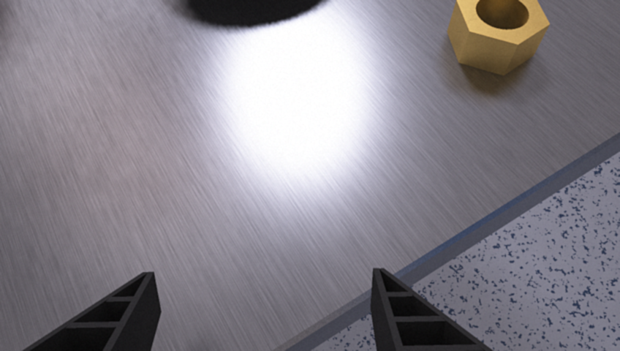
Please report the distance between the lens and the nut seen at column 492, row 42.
Around 0.228 m.
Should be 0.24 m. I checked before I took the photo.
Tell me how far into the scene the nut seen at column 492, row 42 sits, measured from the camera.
0.24 m.
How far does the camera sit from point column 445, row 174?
Around 0.223 m.
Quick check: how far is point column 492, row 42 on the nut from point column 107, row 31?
Around 0.203 m.
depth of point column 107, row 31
Around 0.273 m.
